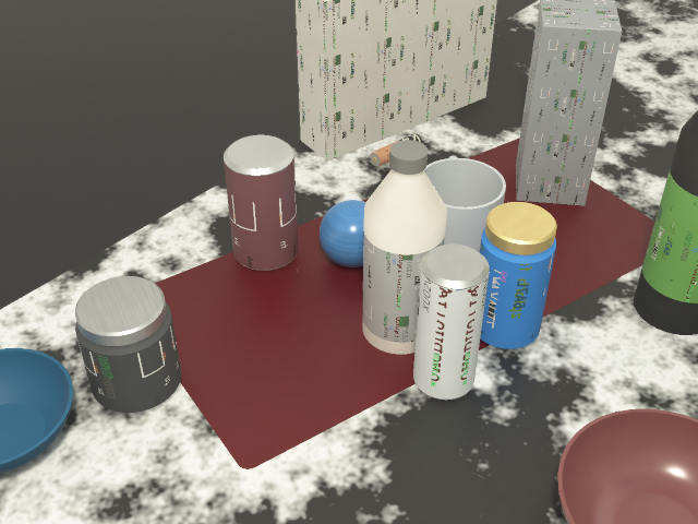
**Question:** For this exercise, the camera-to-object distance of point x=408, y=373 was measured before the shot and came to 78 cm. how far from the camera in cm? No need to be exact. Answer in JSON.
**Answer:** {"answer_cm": 78}

